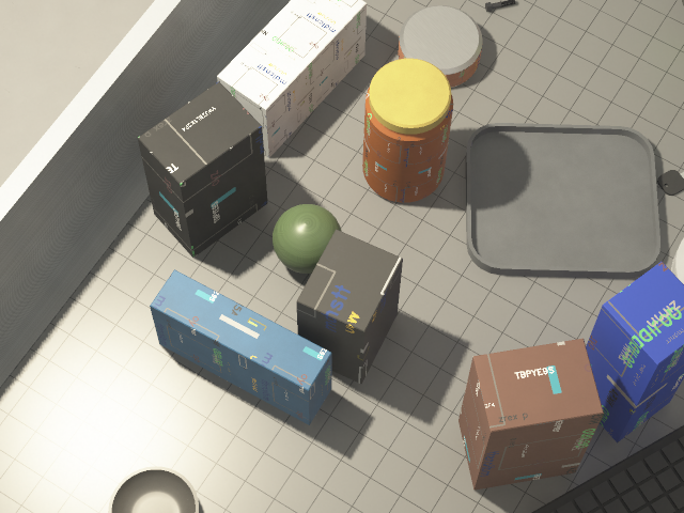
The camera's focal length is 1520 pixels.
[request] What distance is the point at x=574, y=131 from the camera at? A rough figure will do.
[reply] Roughly 1.5 m.
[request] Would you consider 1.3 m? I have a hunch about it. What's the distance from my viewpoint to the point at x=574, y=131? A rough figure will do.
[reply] Roughly 1.5 m.
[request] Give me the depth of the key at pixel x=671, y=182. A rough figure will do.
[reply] Roughly 1.5 m.
